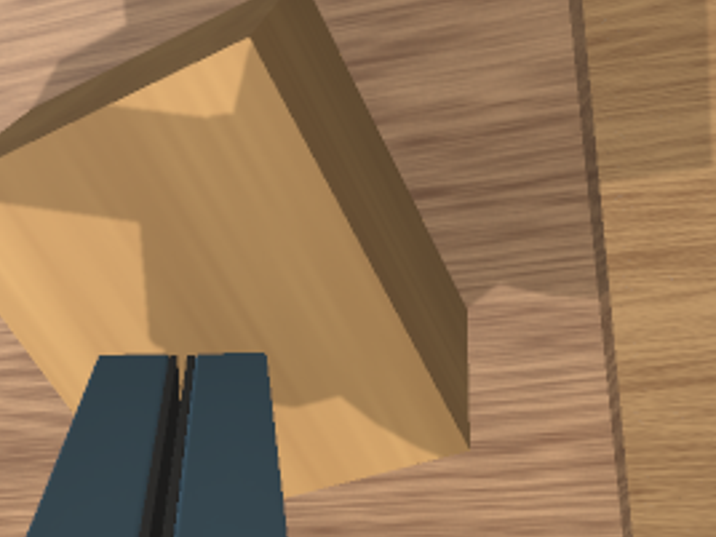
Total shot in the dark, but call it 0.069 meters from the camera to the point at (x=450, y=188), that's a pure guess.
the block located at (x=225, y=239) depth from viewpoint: 0.098 meters.
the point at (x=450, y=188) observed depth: 0.127 meters.
